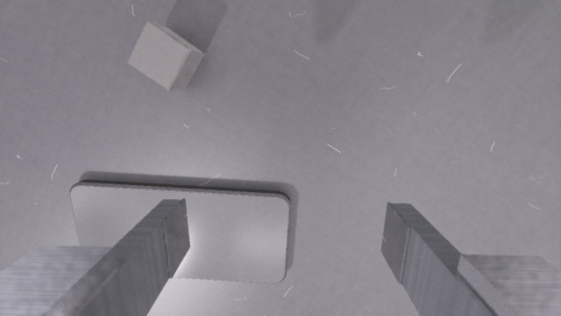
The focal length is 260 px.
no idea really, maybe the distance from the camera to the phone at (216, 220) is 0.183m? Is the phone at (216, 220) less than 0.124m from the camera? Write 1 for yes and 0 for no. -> 0
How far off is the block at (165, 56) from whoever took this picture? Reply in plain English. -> The distance from the camera to the block at (165, 56) is 0.132m.
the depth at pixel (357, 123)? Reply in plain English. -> Pixel (357, 123) has a depth from the camera of 0.164m.
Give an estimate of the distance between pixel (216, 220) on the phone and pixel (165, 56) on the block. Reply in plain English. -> The vector from pixel (216, 220) on the phone to pixel (165, 56) on the block has a length of 0.106m.
